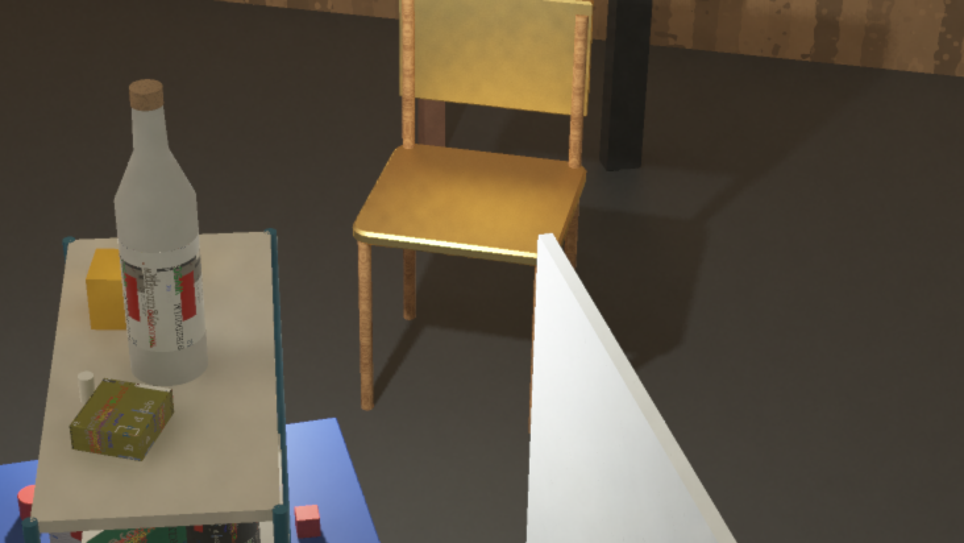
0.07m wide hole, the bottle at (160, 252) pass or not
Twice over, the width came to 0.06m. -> Yes.
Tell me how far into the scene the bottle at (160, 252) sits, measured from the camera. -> 1.42m.
